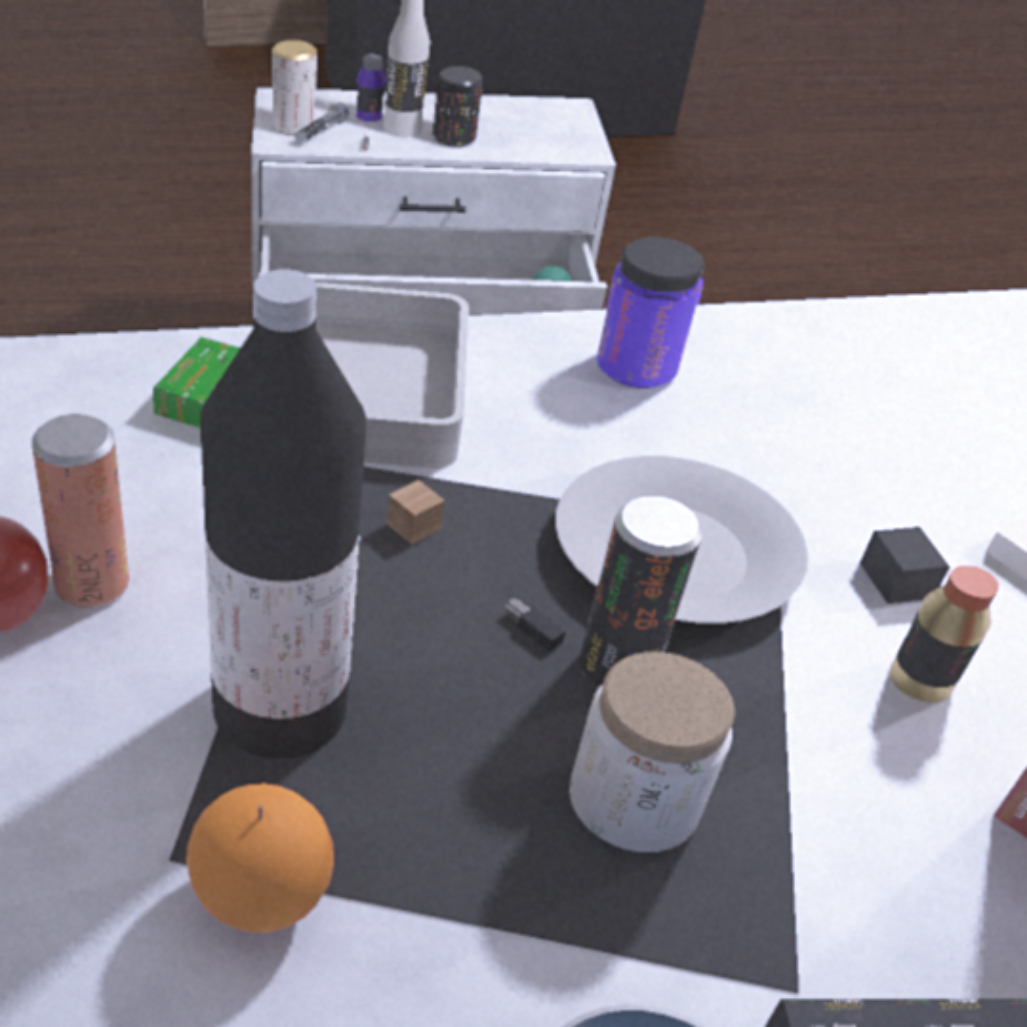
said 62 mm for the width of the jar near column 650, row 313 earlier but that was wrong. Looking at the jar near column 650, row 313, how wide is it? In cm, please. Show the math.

Depth ≈ 106.3 cm
Edges: (608, 301), (691, 324)
Apparent span = sqrt((691 - 608)^2 + (324 - 301)^2) = 86 px
Focal length ≈ 1280 px
Real span = depth * apparent span / focal length = 106.3 * 86 / 1280 = 7.1 cm
